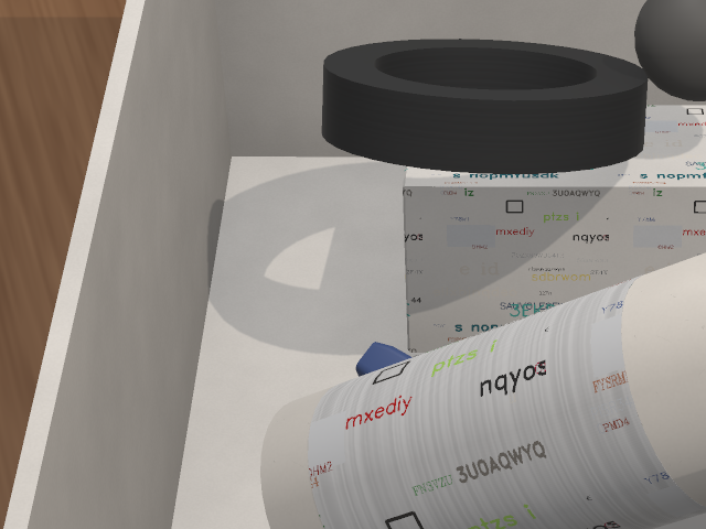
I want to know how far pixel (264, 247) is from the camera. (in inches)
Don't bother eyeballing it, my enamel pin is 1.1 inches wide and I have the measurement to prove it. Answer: Roughly 36.5 inches.
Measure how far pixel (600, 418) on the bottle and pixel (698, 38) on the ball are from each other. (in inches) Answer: Looks like 10.3 inches.
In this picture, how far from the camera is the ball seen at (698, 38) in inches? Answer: It's about 31 inches away.
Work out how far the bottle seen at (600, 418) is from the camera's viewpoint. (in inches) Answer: Approximately 22 inches.
